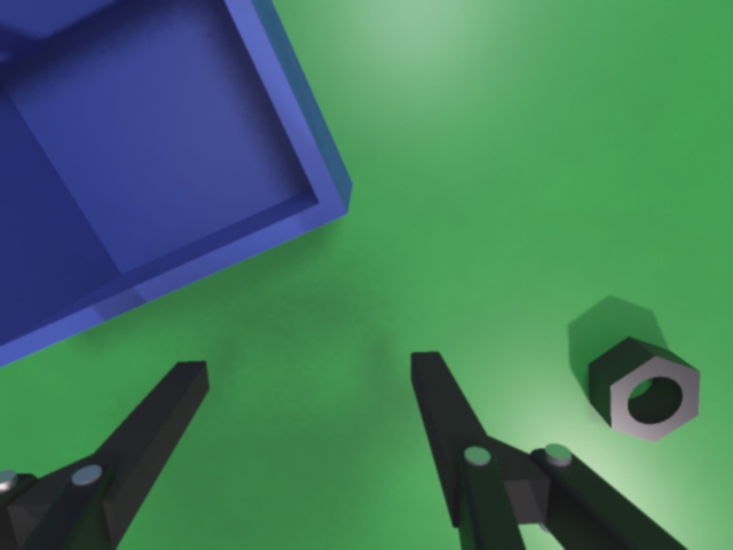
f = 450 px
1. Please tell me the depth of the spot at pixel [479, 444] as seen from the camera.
About 9.2 cm
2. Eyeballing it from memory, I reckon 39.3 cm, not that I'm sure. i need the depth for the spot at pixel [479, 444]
About 9.2 cm
